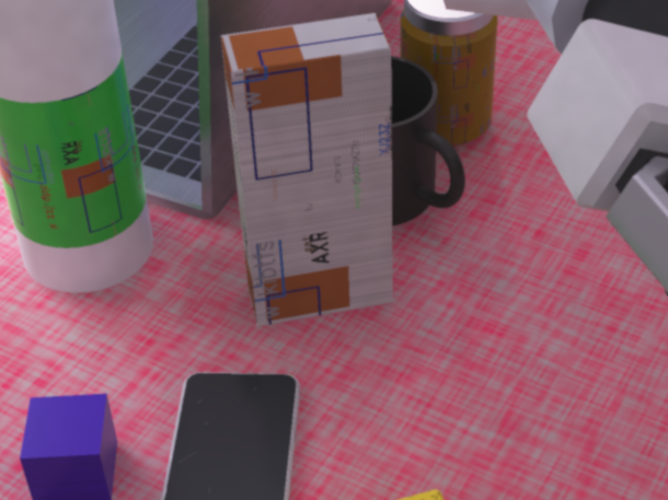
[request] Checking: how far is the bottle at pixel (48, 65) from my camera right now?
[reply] Roughly 29.5 inches
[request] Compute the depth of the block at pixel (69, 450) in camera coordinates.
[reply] Roughly 28.4 inches
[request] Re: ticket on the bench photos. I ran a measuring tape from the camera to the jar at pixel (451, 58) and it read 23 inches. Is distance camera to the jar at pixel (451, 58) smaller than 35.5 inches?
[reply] Yes
